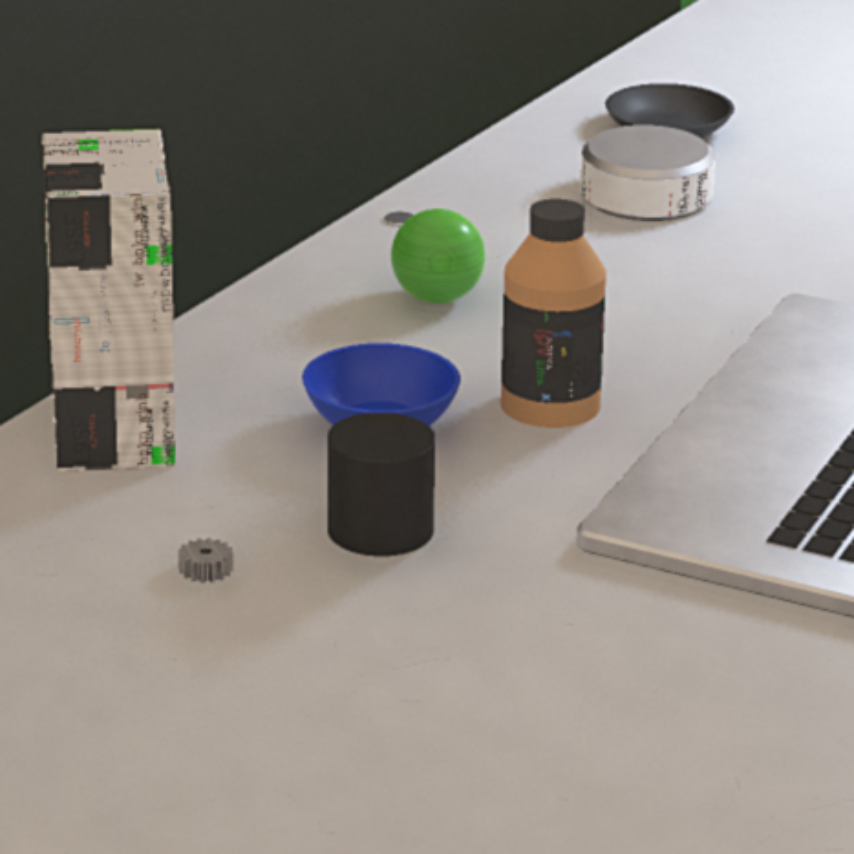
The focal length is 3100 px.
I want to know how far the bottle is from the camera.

Depth: 1.68 meters.

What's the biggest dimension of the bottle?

I make the bottle about 0.13 meters.

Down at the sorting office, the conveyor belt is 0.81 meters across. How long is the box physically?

Approximately 0.18 meters.

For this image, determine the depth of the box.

Estimated at 1.62 meters.

